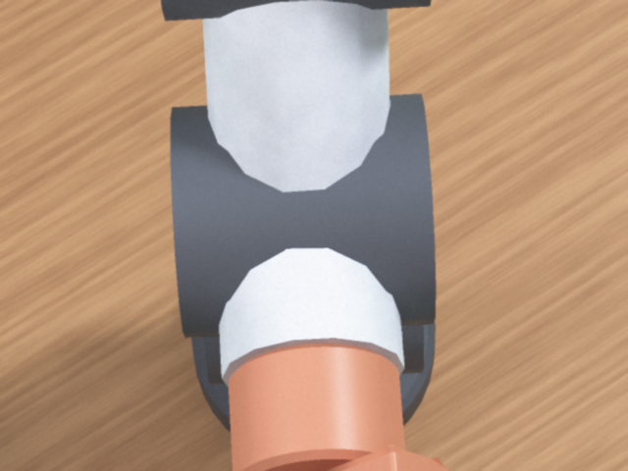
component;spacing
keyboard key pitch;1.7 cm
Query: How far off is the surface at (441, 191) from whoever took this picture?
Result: About 139.2 cm.
